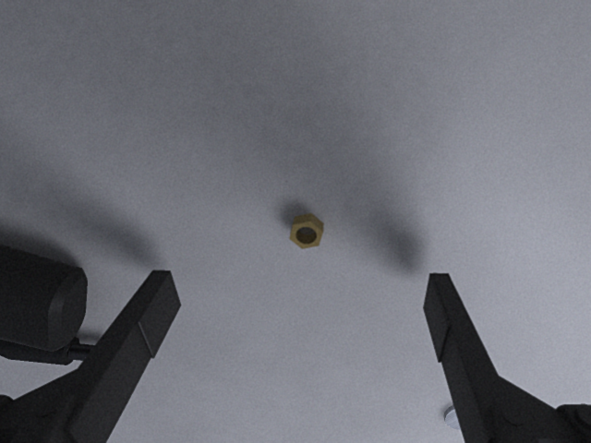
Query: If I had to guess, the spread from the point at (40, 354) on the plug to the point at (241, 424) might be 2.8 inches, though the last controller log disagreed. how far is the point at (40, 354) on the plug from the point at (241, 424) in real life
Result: about 3.8 inches
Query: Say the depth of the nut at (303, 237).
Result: about 4.5 inches
